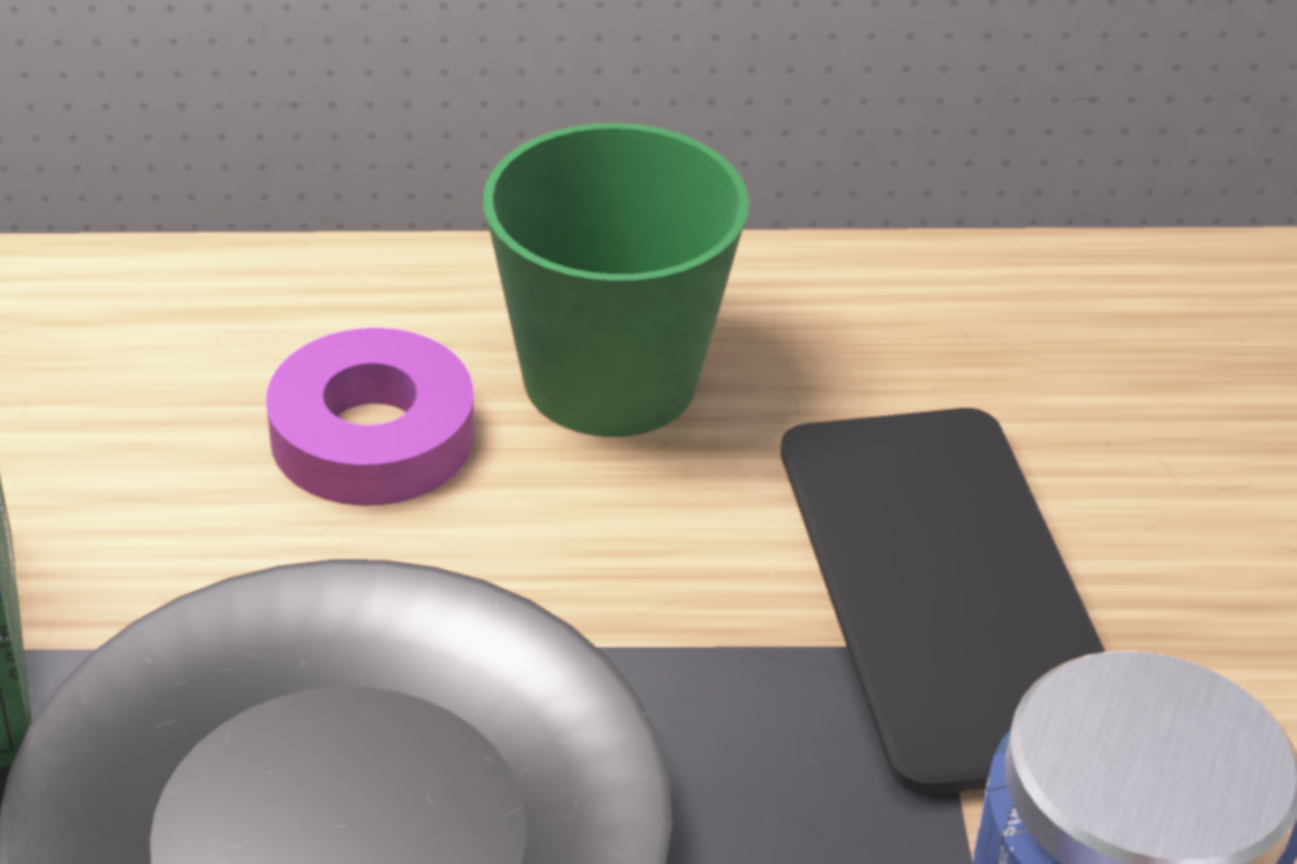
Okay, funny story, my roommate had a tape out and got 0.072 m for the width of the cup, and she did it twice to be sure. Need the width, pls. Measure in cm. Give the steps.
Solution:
True size ≈ 7.2 cm (your figure)
So the width is 7.2 cm.
